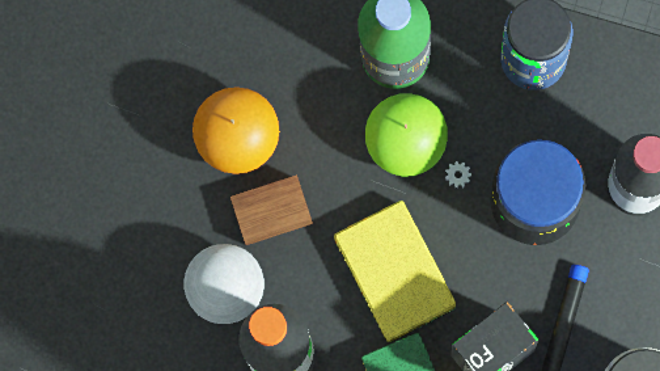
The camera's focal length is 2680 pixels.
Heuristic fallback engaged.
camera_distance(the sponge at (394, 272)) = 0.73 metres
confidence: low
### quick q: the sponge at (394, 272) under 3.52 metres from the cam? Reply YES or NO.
YES

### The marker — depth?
2.42 metres

